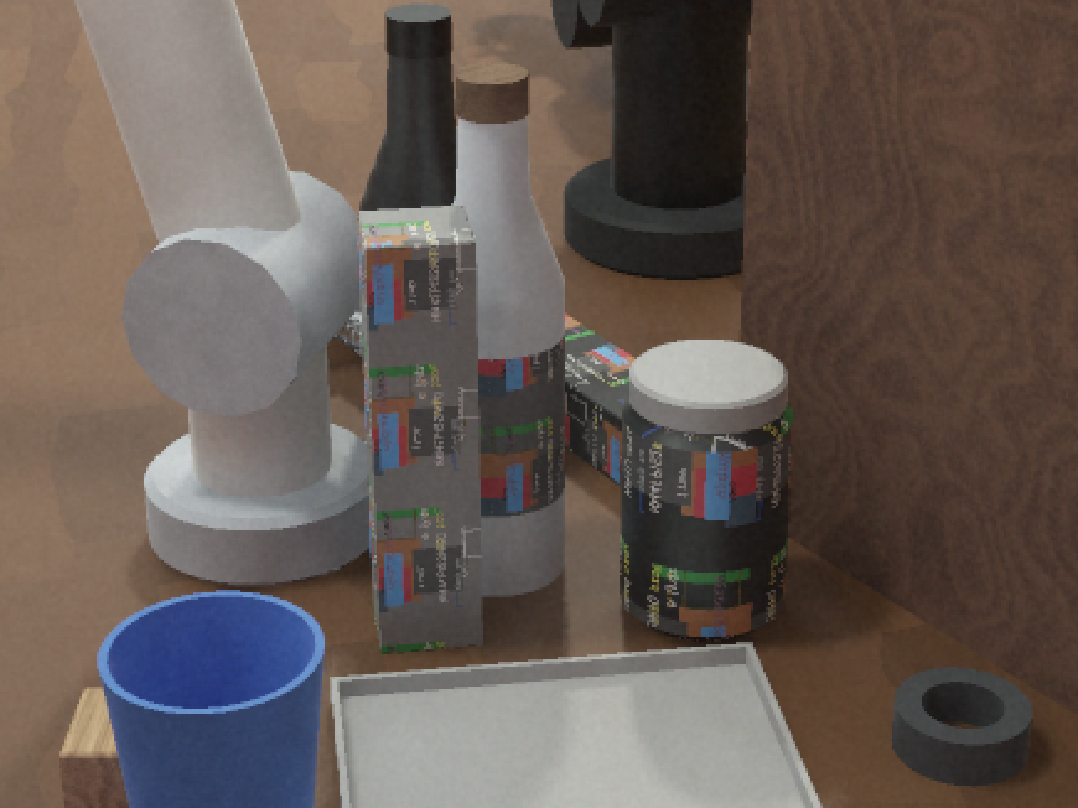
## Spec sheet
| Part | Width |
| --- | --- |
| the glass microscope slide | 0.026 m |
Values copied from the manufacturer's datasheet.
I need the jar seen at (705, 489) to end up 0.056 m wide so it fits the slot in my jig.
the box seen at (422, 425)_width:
0.044 m
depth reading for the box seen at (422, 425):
0.868 m
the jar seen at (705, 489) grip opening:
0.069 m
